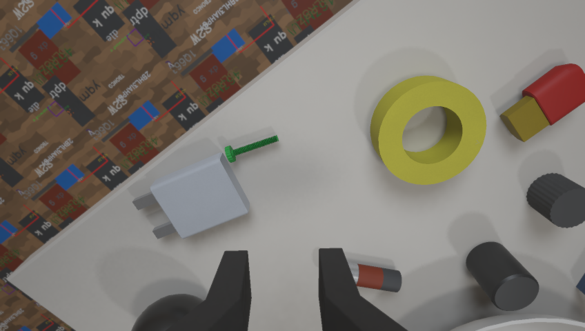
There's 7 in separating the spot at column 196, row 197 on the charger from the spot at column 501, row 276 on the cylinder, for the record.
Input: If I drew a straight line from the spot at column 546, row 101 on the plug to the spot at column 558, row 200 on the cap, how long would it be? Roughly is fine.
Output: 2 in
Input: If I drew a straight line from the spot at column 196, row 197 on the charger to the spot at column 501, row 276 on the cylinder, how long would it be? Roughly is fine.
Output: 7 in
